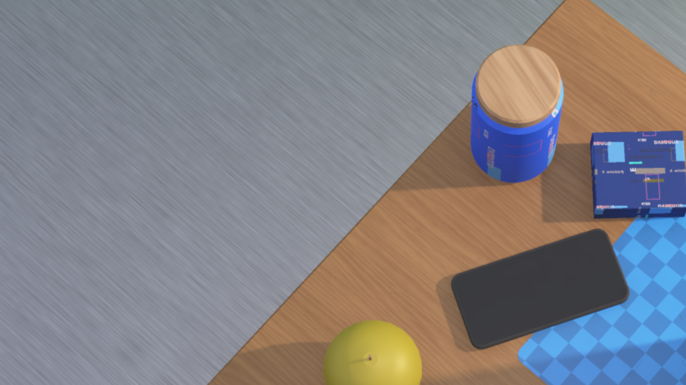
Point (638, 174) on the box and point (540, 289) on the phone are 0.13 m apart.
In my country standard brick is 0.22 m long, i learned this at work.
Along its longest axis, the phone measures 0.14 m.
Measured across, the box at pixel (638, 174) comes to 0.08 m.
